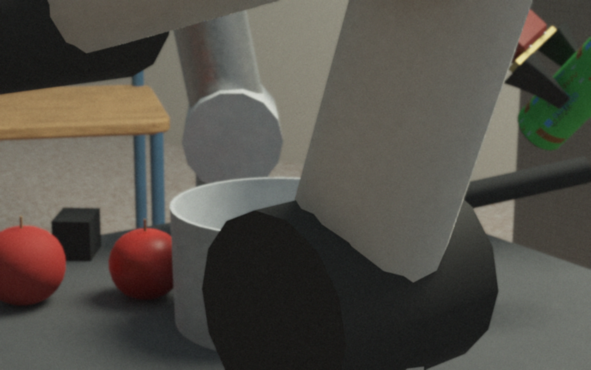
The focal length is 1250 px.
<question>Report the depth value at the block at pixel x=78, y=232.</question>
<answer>113.2 centimeters</answer>
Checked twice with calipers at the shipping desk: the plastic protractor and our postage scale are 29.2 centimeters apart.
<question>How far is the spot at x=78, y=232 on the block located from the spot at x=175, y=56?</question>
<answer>317.7 centimeters</answer>
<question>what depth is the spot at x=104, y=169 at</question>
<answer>399.2 centimeters</answer>
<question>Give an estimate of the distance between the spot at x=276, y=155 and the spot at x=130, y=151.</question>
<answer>314.5 centimeters</answer>
